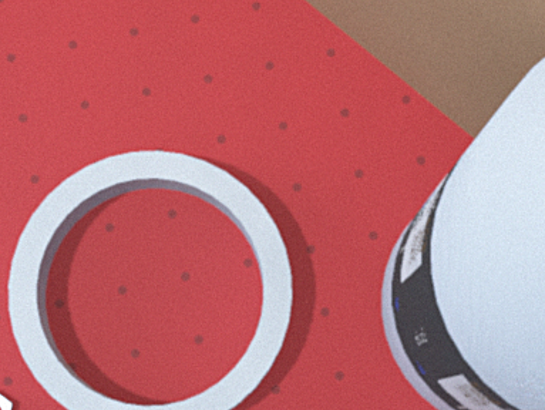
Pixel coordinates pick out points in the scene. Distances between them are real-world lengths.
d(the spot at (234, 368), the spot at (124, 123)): 9.4 centimetres.
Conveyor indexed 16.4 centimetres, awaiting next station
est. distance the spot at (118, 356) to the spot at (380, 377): 9.1 centimetres.
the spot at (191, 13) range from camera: 56.7 centimetres.
